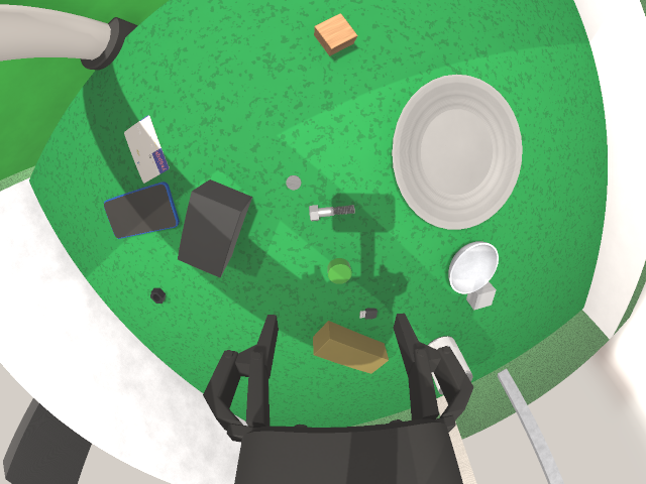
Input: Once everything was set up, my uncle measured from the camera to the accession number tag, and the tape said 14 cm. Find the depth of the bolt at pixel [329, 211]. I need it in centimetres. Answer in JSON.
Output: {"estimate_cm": 32}
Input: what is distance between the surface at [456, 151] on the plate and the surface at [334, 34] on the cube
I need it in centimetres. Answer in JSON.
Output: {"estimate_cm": 22}
